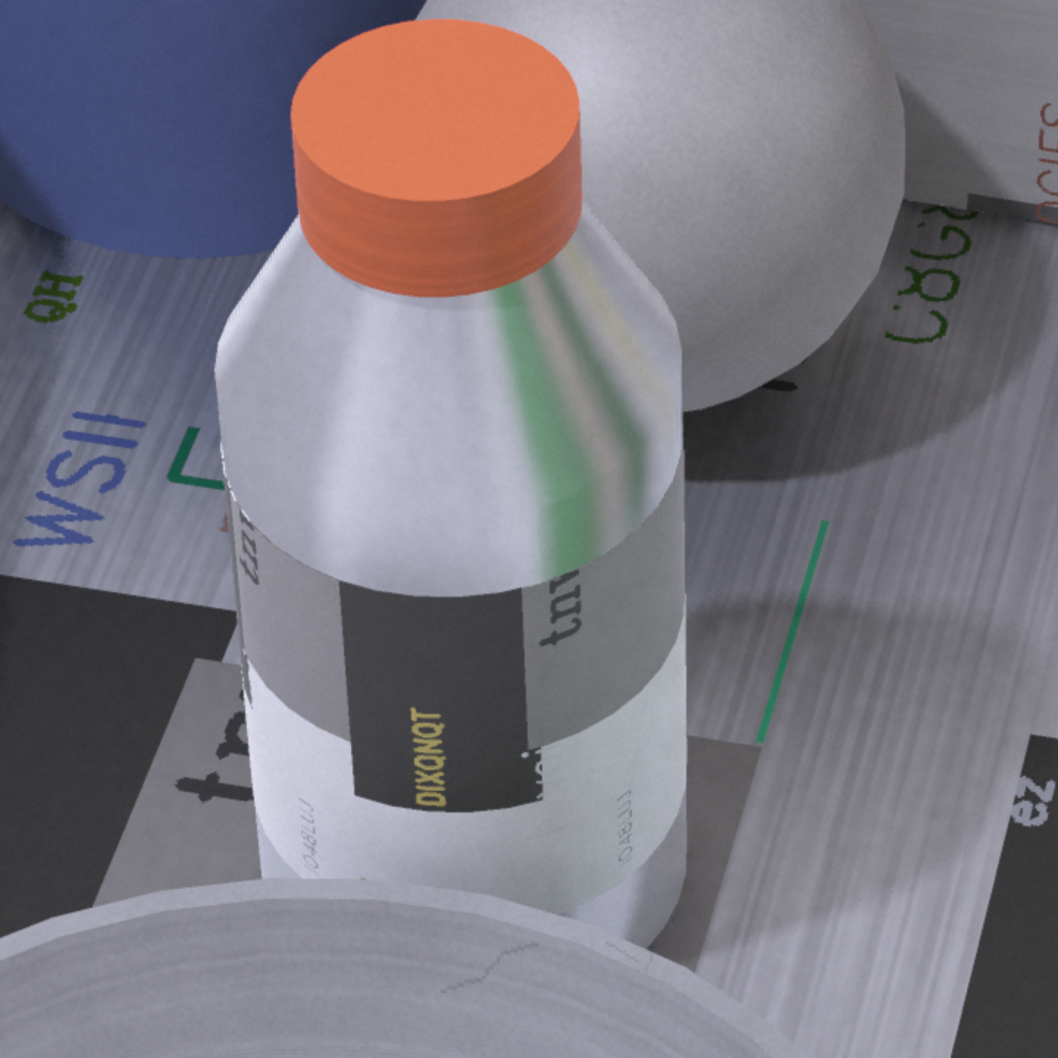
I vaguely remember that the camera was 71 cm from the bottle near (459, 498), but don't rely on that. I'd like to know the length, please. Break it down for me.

Distance ≈ 56.8 cm
Edge pixels: (440, 19), (459, 889)
Span in pixels = √((459 - 440)² + (889 - 19)²) = 870 px
Focal length ≈ 5220 px
Physical span = distance × span in pixels / focal length = 56.8 × 870 / 5220 = 9.5 cm
